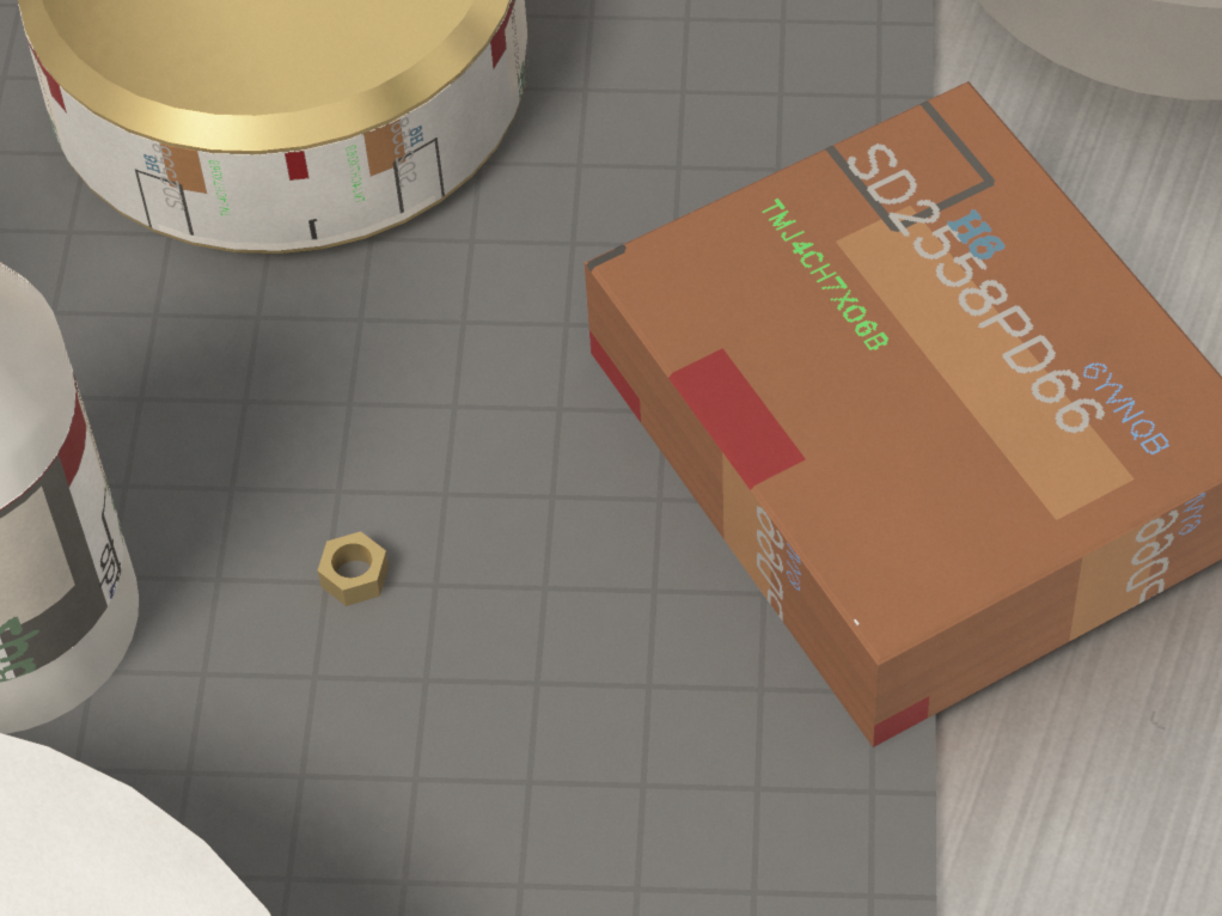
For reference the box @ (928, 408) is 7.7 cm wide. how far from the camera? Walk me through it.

Actual size = 7.7 cm (your figure)
Endpoints: (725, 541), (1121, 258)
Size in the image = √((1121 - 725)² + (541 - 258)²) = 487 px
Focal length ≈ 3110 px
Depth = focal length × actual size / size in the image = 3110 × 7.7 / 487 = 49.2 cm
